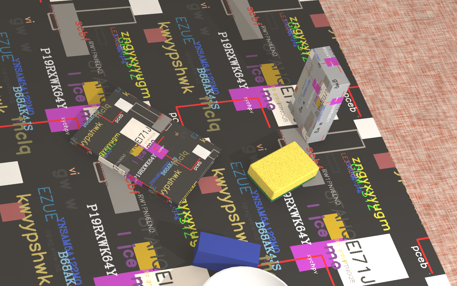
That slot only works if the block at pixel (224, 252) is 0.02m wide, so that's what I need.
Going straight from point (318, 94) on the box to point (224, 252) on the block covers 0.36m.
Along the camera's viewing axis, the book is 2.22m out.
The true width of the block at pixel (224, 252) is 0.05m.
